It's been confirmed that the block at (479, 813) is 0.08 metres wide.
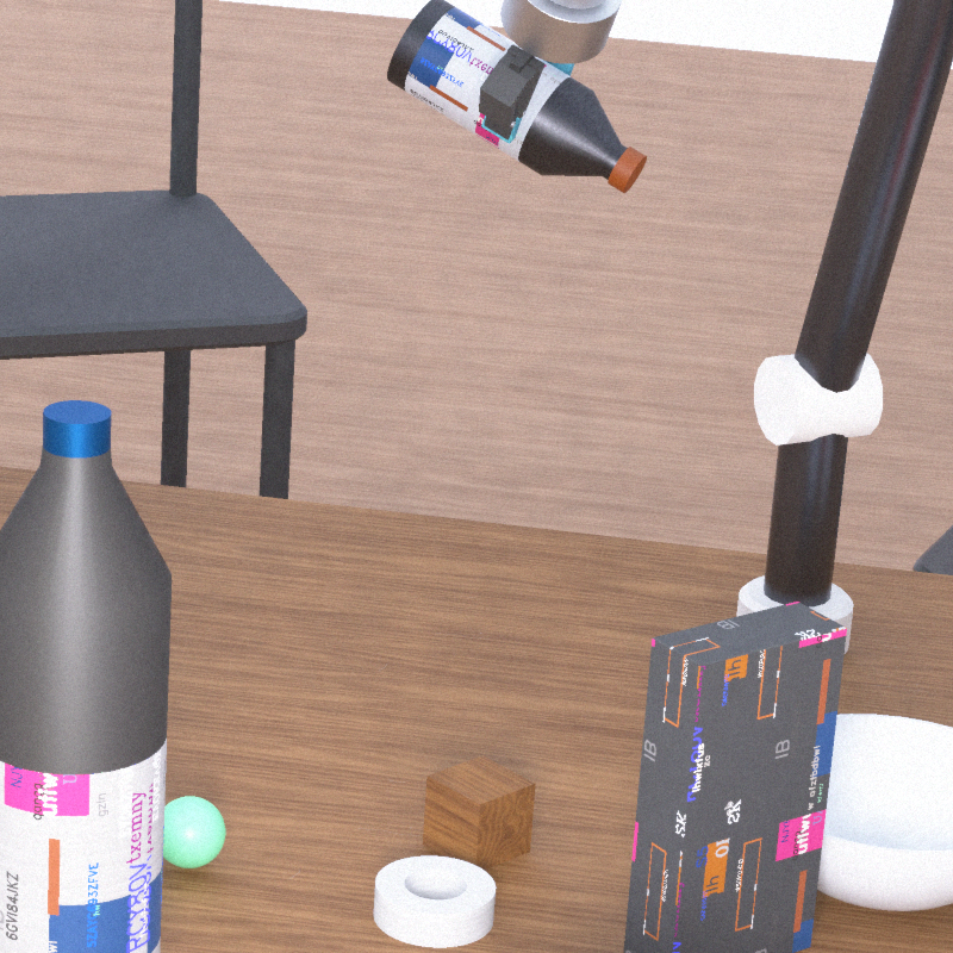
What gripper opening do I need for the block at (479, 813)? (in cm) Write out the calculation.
Physical span = 8.0 cm (from the question)
Answer: 8.0 cm
